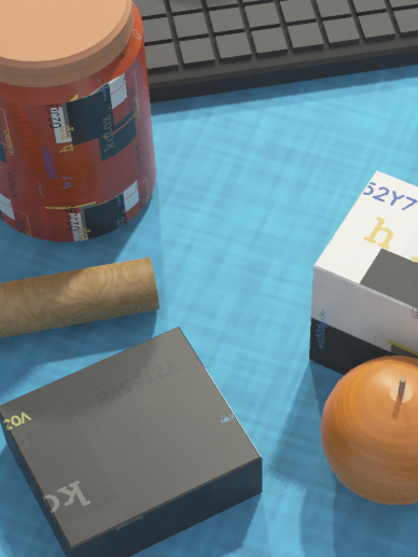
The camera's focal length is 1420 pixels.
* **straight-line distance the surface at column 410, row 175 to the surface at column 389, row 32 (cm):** 8.4
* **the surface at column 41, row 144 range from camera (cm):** 62.9
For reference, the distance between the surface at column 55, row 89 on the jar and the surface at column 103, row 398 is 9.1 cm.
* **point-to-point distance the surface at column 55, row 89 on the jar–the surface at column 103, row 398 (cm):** 9.1
